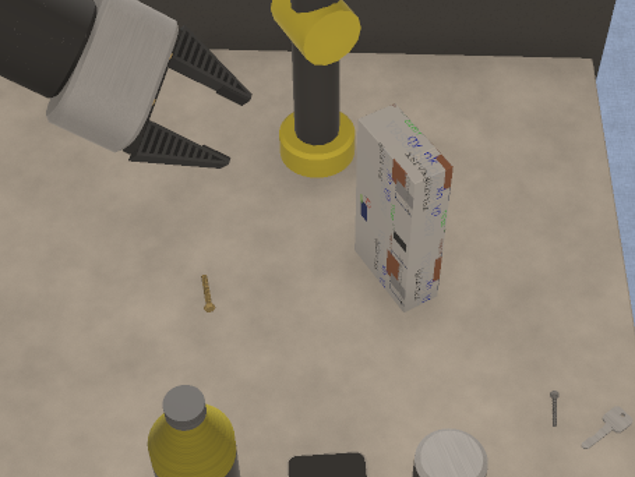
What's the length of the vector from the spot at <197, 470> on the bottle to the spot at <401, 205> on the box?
11.5 inches.
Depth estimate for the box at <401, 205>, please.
37.3 inches.
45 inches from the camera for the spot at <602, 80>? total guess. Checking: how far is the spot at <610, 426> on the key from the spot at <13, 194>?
24.9 inches.
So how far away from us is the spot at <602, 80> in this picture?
92.8 inches.
